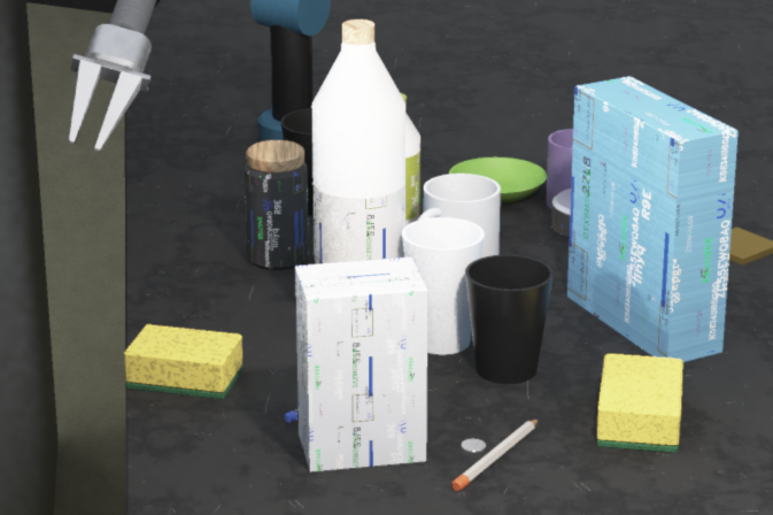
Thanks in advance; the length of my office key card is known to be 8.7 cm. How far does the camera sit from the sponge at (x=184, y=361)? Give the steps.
Actual size: about 11.0 cm
Endpoints: (124, 355), (241, 368)
Apparent size = sqrt((241 - 124)^2 + (368 - 355)^2) = 118 px
Focal length: about 1990 px
Distance from the camera = focal length * actual size / apparent size = 1990 * 11.0 / 118 = 185.5 cm
